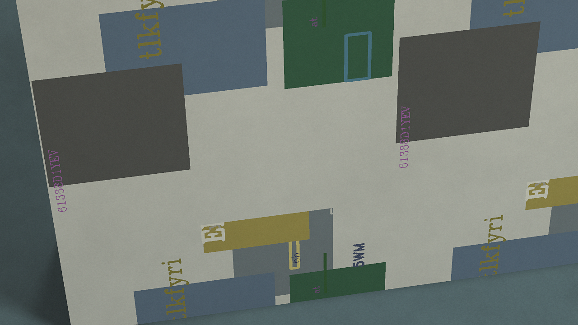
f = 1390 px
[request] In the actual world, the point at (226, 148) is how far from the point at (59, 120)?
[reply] 2.3 in
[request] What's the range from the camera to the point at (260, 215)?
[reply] 20.1 in
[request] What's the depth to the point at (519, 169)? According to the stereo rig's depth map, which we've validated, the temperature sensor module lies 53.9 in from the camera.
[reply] 20.4 in
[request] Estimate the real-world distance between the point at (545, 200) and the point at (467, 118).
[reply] 2.2 in
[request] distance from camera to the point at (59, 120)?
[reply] 18.4 in
